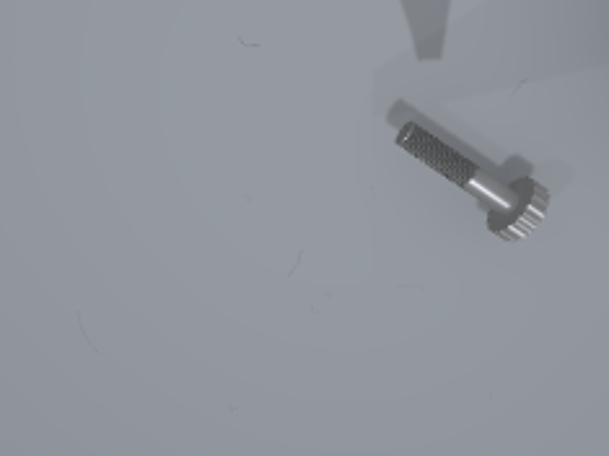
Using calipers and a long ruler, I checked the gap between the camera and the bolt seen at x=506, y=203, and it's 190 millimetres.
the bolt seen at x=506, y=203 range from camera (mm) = 190
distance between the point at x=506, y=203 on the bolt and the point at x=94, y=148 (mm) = 119
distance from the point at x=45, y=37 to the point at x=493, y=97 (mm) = 125
